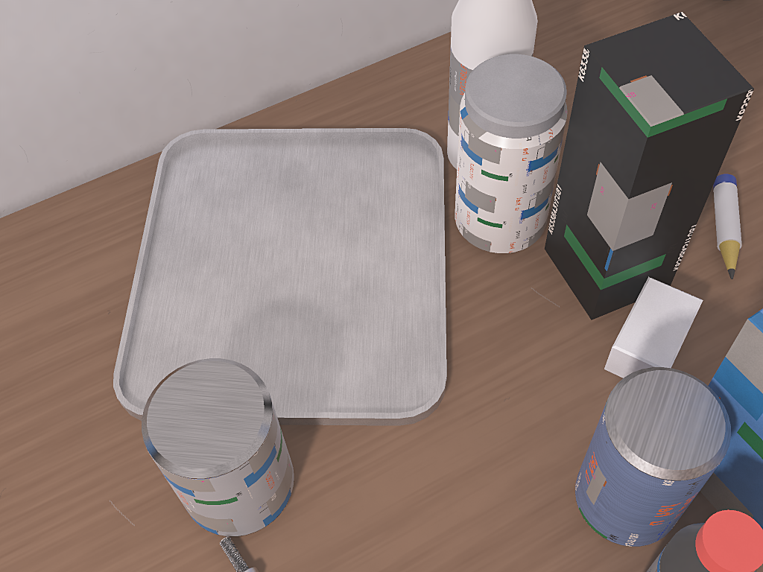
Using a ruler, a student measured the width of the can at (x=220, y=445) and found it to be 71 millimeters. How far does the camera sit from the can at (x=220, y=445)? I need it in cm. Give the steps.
True size ≈ 7.1 cm (given)
Opposite edges: (160, 468), (280, 428)
Size in pixels = √((280 - 160)² + (468 - 428)²) = 126 px
Focal length ≈ 900 px
Depth = focal length · true size / size in pixels = 900 · 7.1 / 126 = 50.7 cm
